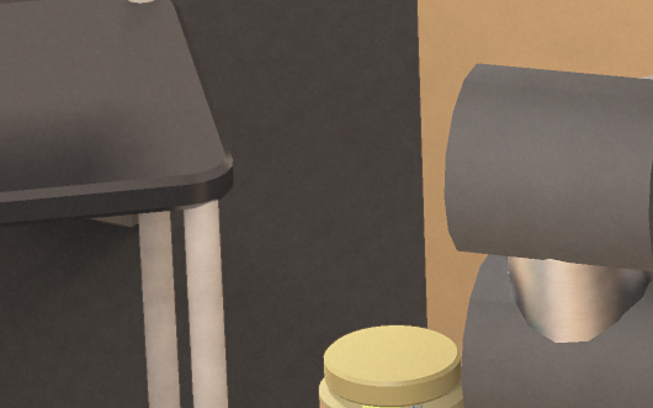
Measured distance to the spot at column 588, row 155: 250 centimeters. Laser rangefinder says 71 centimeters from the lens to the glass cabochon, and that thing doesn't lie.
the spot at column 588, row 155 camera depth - 250 centimeters
